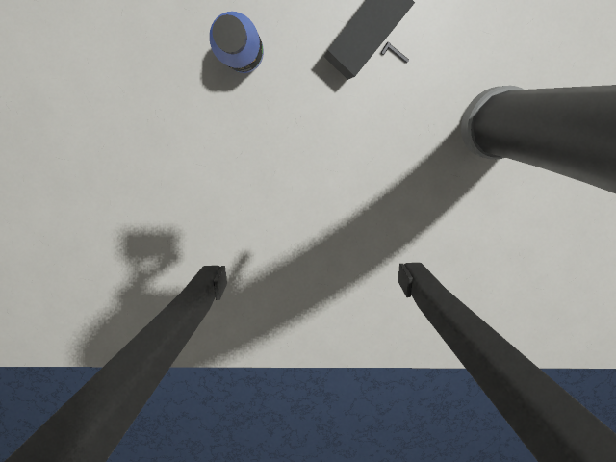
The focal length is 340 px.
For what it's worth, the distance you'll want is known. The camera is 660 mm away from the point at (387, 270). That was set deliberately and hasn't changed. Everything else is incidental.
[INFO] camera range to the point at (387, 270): 660 mm
